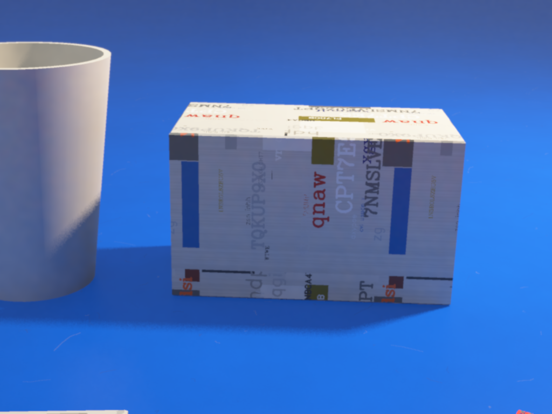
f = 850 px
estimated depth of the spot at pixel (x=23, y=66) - 406 mm.
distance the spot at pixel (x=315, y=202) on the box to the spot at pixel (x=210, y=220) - 47 mm.
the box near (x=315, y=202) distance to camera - 369 mm.
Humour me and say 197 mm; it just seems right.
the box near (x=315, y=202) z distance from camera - 369 mm.
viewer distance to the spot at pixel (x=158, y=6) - 1657 mm.
